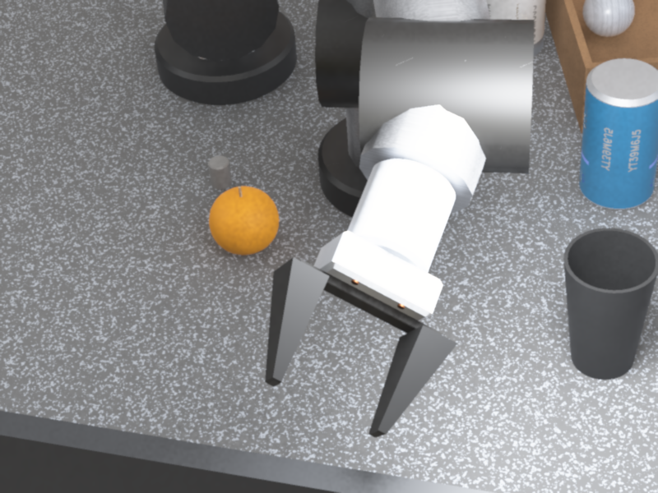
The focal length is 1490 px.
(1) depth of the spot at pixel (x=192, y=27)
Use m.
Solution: 1.41 m
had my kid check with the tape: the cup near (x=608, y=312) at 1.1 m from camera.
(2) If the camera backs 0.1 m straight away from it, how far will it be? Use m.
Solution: 1.2 m
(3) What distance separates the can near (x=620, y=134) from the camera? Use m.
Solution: 1.24 m
